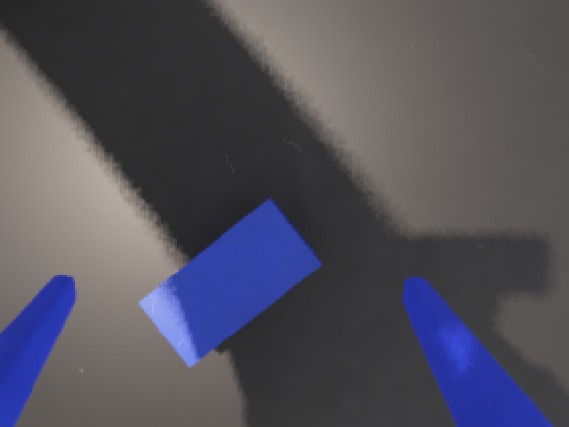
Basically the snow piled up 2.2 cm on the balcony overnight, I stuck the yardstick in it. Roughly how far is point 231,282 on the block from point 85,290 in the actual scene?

10.3 cm

